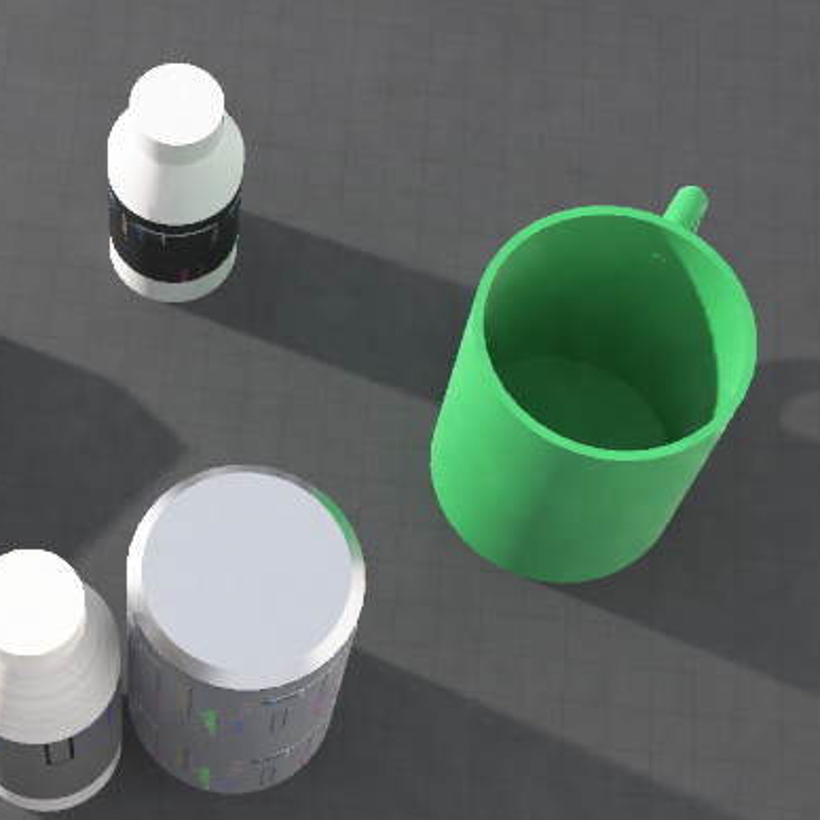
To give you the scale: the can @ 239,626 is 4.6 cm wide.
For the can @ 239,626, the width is 4.6 cm.
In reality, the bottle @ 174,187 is 3.2 cm wide.
